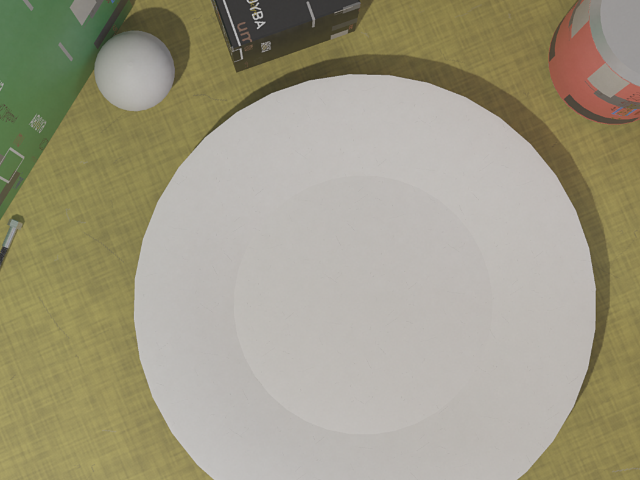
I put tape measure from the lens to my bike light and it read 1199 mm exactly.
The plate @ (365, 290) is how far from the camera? 821 mm
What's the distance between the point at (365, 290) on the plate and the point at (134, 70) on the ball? 159 mm
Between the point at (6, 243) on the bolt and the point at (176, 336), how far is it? 99 mm
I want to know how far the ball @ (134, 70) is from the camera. 790 mm
